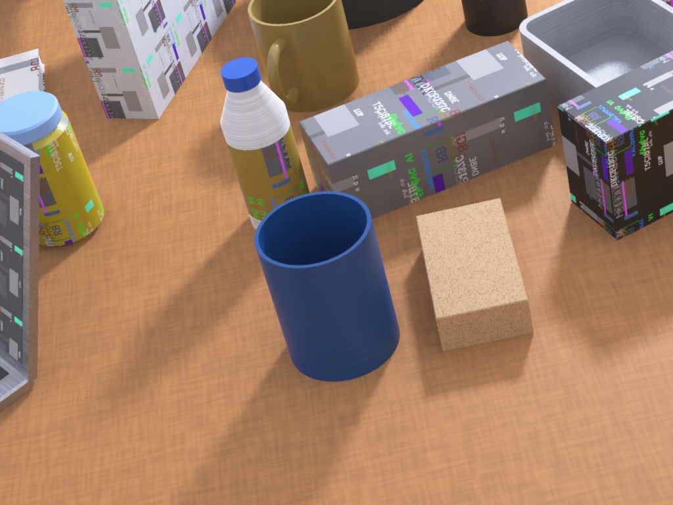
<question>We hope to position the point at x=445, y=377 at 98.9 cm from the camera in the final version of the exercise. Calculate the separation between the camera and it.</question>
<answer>108.1 cm</answer>
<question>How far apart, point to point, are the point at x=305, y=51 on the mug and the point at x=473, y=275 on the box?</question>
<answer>33.3 cm</answer>
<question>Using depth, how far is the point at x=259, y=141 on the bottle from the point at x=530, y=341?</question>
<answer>27.3 cm</answer>
